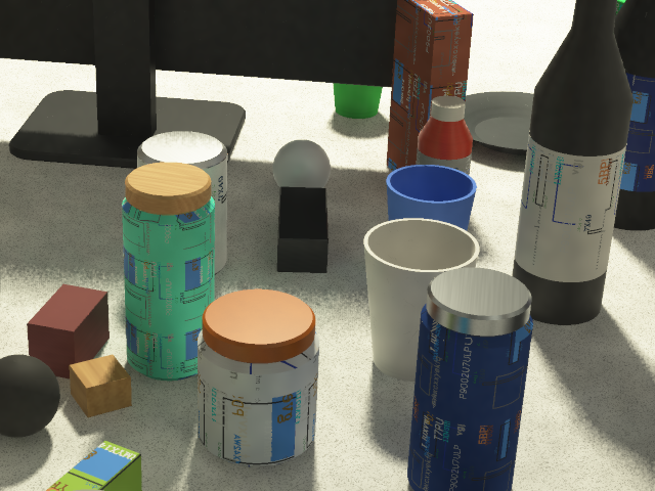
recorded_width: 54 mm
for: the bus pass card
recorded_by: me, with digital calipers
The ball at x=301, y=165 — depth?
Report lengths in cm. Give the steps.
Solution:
Real span: about 5.3 cm
Edge pixels: (273, 162), (329, 164)
Span in the image = sqrt((329 - 273)^2 + (164 - 162)^2) = 56 px
Focal length: about 1370 px
Distance from the camera = focal length * real span / span in the image = 1370 * 5.3 / 56 = 129.7 cm
